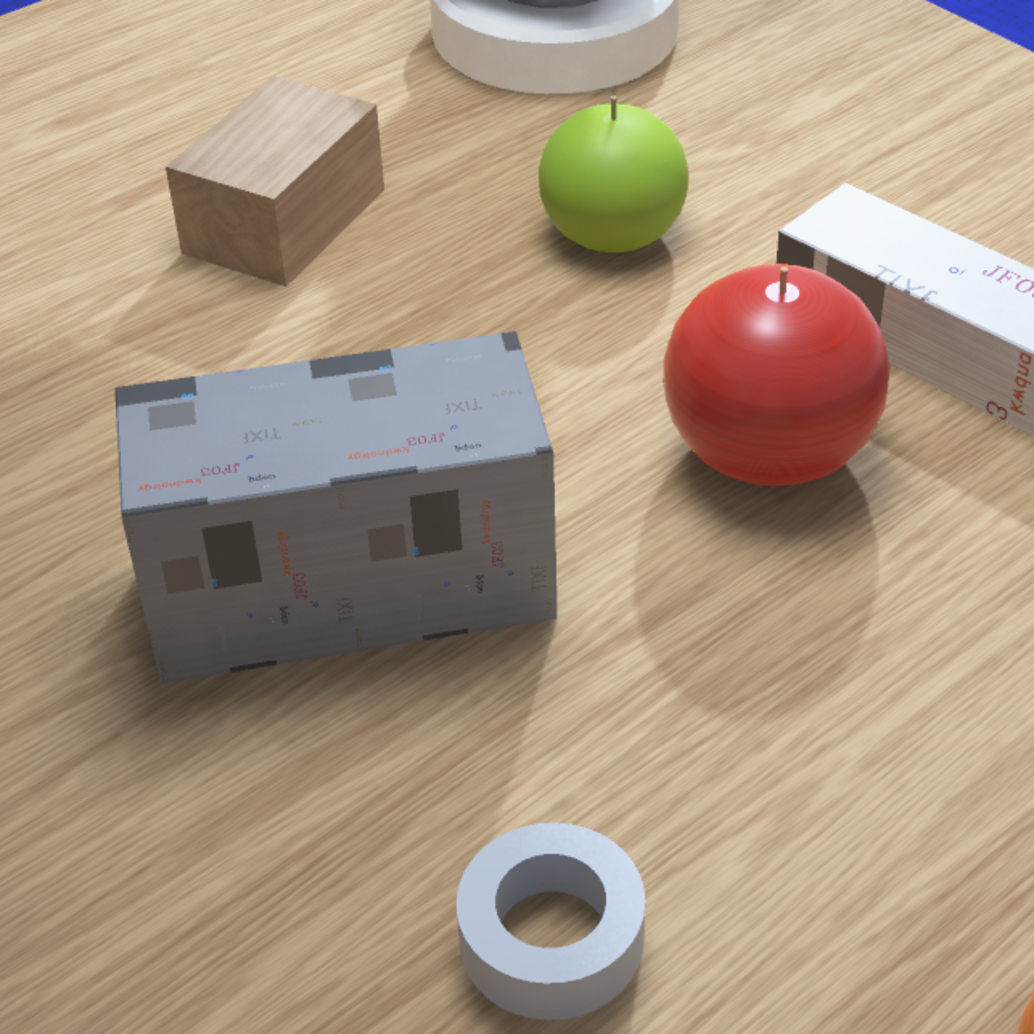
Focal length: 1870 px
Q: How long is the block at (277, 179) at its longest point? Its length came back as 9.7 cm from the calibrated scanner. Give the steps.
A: Actual span = 9.7 cm (as stated)
So the length is 9.7 cm.
